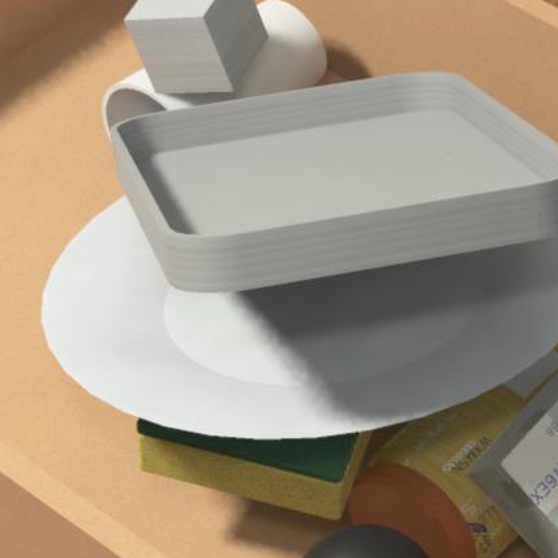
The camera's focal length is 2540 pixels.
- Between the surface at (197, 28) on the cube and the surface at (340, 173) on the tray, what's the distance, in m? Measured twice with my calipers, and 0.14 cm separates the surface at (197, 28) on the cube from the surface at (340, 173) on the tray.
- About 0.142 metres, going by the photo. Is 0.14 cm a typo?
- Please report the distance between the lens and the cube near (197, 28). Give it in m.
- Looks like 1.284 metres.
